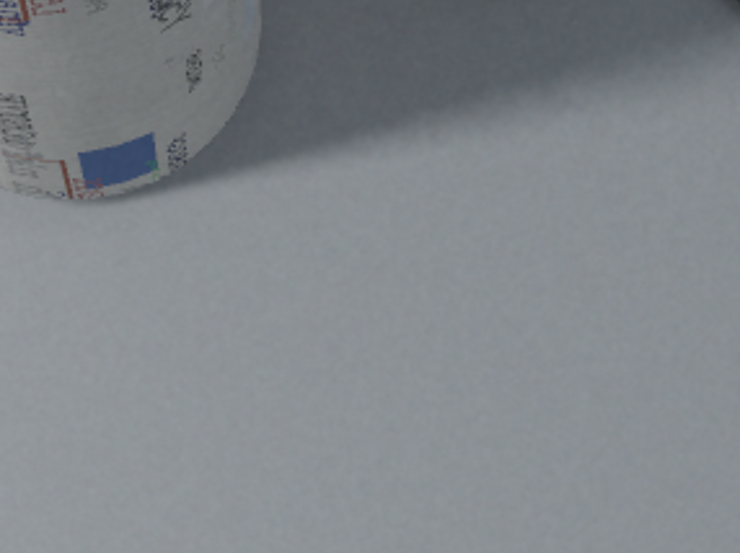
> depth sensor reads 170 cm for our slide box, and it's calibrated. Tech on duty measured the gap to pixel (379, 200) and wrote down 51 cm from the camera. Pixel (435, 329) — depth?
Depth: 50.2 cm.
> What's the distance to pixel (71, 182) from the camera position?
The camera is 49 cm from pixel (71, 182).
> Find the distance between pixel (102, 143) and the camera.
47 cm from the camera.
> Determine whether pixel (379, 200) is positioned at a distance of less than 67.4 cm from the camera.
Yes.
